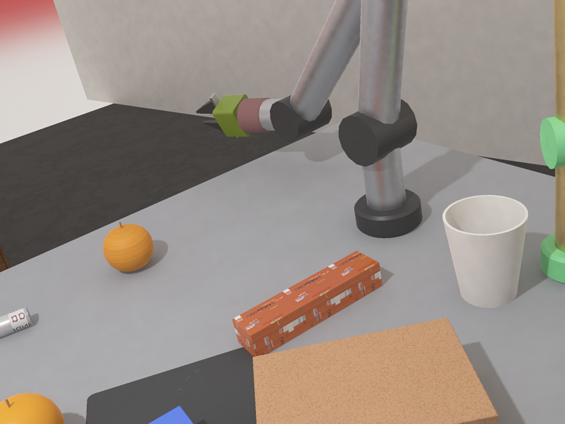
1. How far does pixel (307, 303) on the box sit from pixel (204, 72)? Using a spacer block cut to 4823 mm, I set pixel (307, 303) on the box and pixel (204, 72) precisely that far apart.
4823 mm
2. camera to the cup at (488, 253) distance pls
937 mm
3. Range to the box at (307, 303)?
1017 mm
